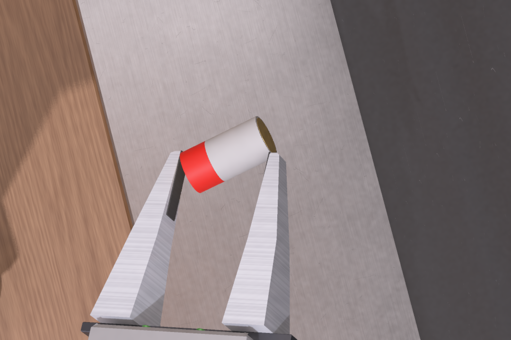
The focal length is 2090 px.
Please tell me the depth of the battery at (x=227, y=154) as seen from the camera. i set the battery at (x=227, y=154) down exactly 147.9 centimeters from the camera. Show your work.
Distance = 147.9 cm, as given
So the depth is 147.9 cm.
